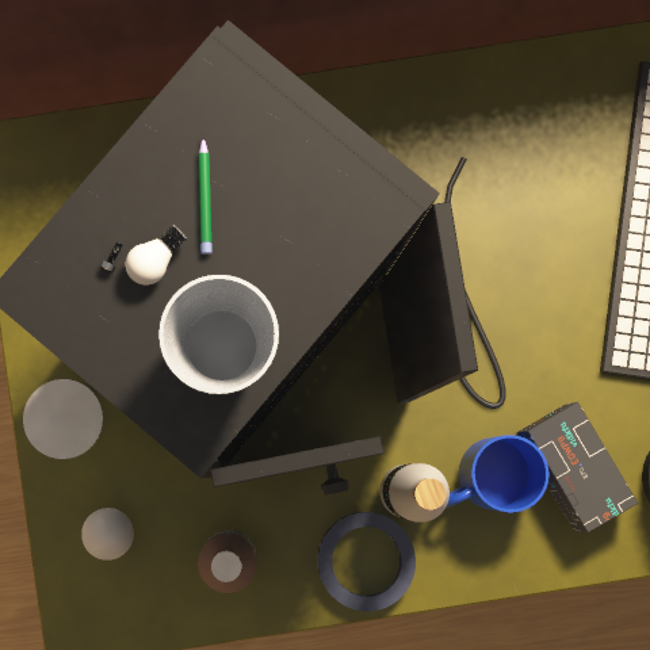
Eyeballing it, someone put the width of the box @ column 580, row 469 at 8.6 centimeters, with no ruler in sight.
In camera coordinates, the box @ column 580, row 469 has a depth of 161.6 centimeters.
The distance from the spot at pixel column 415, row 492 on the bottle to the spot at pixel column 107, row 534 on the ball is 36.1 centimeters.
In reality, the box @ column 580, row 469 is 7.4 centimeters wide.
